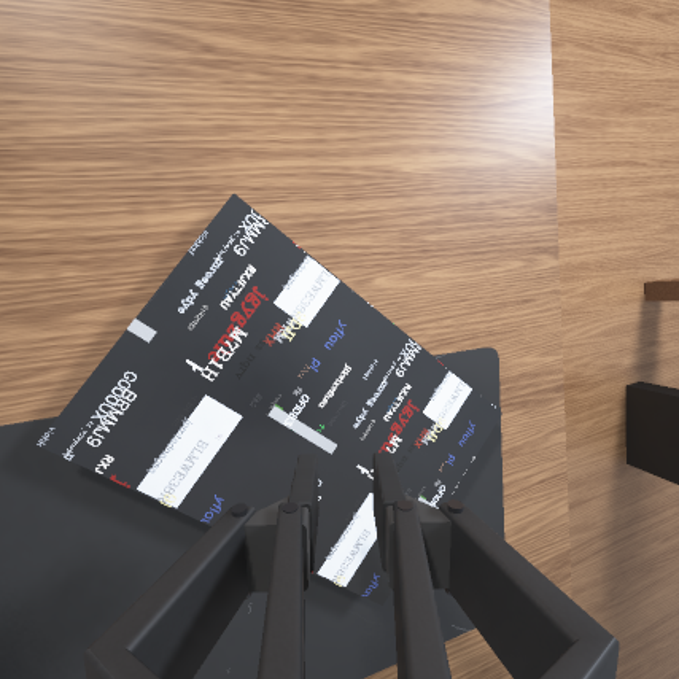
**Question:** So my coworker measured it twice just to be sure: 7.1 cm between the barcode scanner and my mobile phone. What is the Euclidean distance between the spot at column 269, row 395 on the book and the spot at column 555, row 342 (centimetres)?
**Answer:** 21.8

